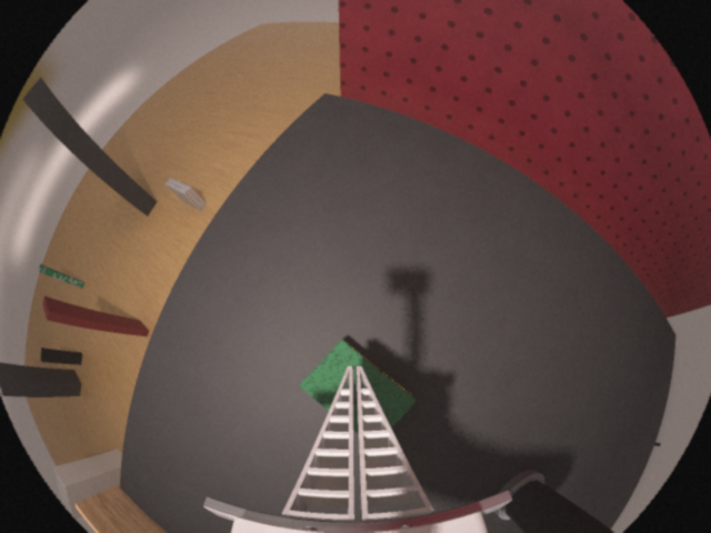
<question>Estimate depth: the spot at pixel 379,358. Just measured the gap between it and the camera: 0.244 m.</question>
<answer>0.244 m</answer>
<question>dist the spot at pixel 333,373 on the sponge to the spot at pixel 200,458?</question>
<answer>0.243 m</answer>
